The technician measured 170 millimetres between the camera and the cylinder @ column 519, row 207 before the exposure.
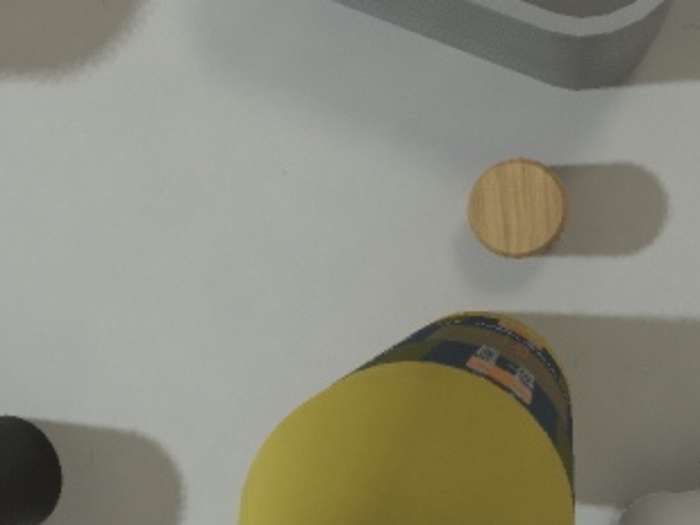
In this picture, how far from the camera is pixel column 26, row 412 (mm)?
228 mm from the camera.

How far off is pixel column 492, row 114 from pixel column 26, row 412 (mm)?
It comes to 151 mm.

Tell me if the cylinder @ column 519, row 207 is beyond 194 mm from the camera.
No

